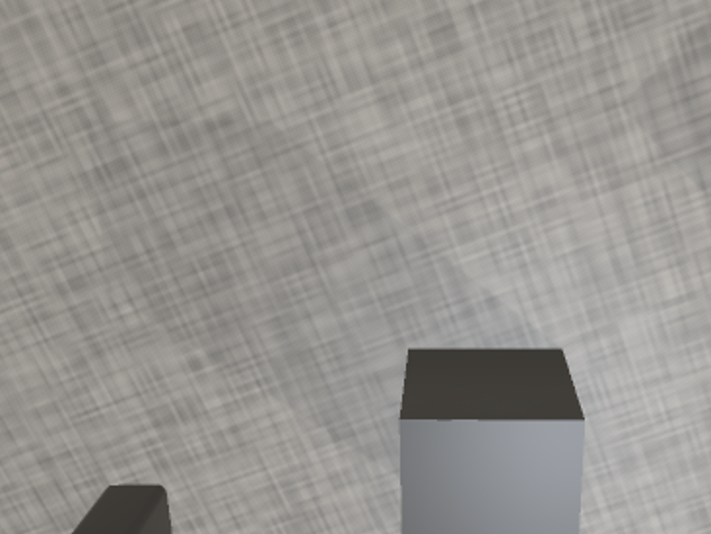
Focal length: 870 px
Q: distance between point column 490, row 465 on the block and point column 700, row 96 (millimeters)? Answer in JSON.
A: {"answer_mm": 109}
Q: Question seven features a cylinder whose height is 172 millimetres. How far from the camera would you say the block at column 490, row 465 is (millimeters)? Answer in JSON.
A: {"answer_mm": 207}
